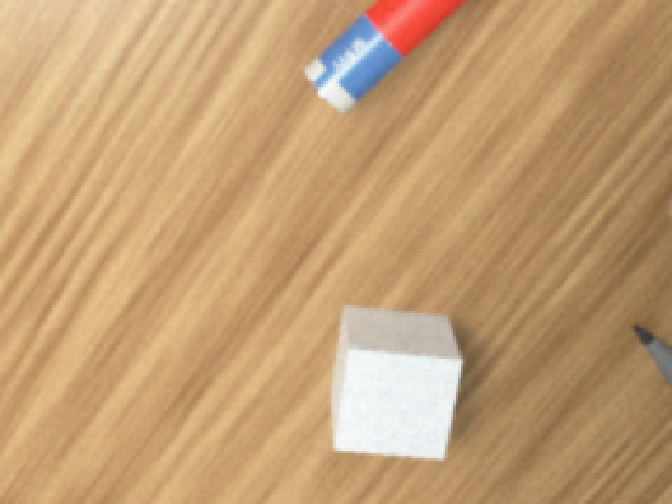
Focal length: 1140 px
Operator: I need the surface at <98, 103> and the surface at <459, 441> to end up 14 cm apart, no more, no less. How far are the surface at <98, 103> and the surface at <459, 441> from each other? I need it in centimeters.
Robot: 17.3 cm.
